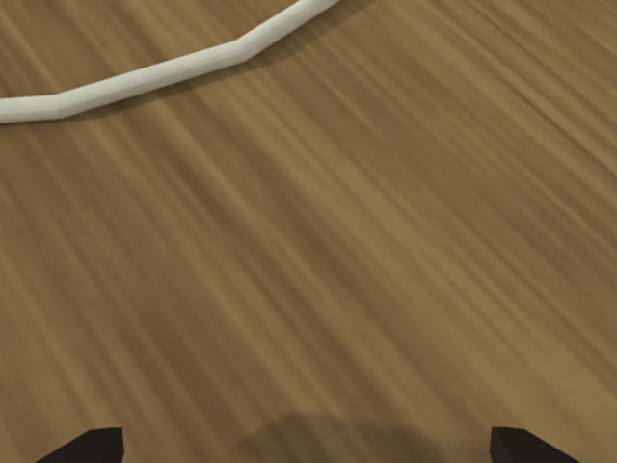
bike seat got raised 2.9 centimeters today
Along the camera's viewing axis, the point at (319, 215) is 11.3 centimeters out.
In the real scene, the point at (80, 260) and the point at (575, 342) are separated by 8.7 centimeters, point to point.
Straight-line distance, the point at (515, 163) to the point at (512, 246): 1.9 centimeters.
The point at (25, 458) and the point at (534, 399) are 8 centimeters apart.
